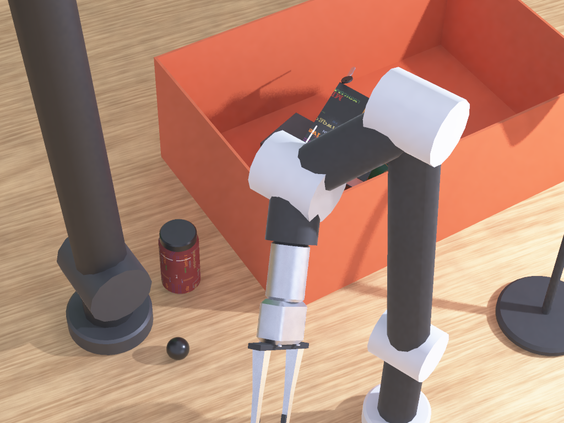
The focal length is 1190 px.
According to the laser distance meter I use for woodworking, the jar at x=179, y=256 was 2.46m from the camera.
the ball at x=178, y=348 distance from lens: 2.41m.
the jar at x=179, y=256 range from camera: 2.46m.
